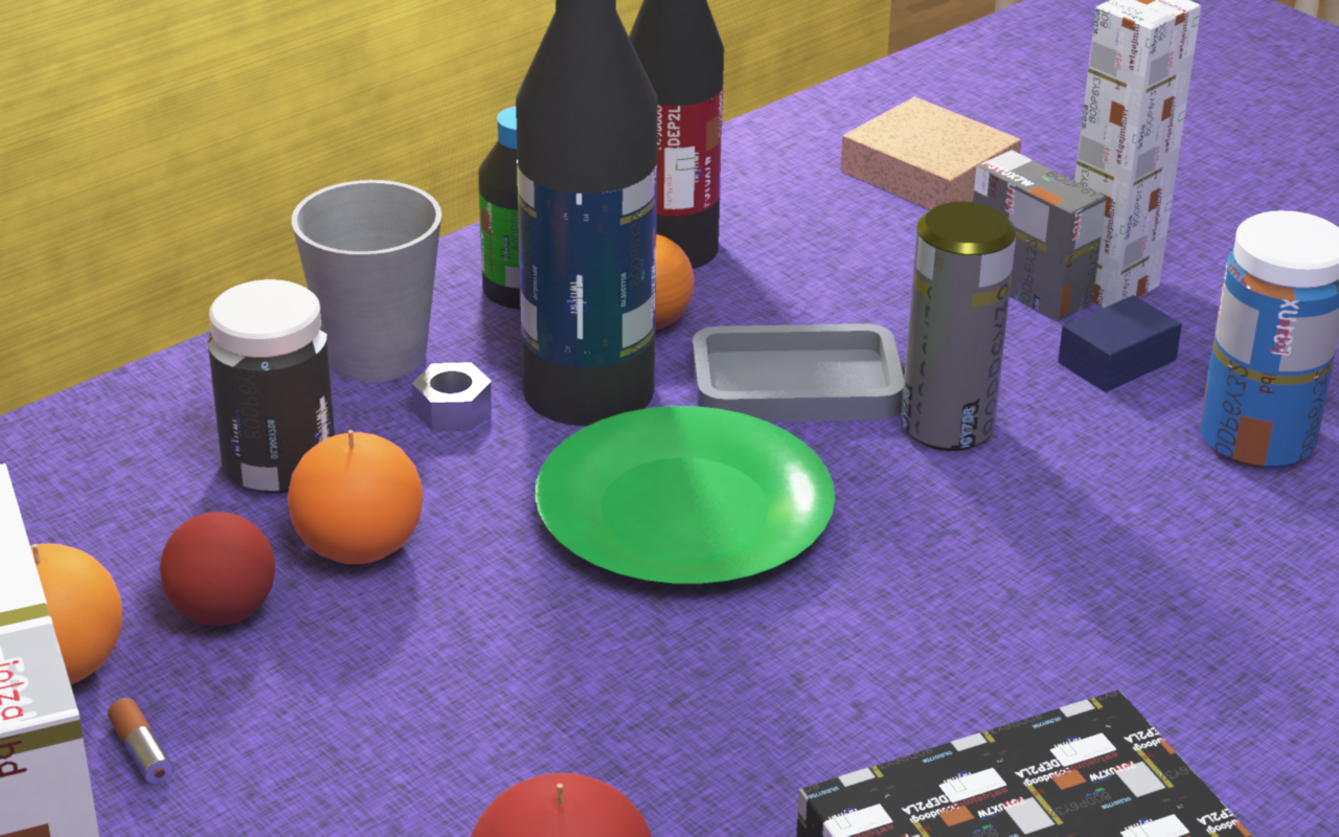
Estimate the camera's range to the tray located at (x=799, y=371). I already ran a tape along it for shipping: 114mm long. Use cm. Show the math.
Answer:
Physical size ≈ 11.4 cm, as given
Endpoints: (694, 374), (901, 371)
Apparent size = √((901 − 694)² + (374 − 371)²) = 207 px
Focal length ≈ 2410 px
Depth = focal length × physical size / apparent size = 2410 × 11.4 / 207 = 132.7 cm
